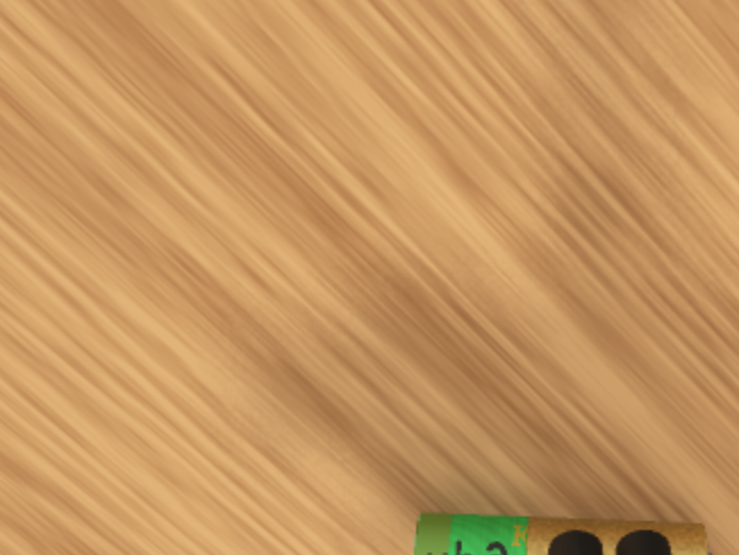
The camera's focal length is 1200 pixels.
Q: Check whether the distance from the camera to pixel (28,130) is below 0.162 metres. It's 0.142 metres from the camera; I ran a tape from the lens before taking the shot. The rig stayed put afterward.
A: Yes.
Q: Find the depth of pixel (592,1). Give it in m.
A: 0.123
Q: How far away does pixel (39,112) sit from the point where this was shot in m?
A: 0.141
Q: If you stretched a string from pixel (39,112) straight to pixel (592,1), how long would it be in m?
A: 0.064
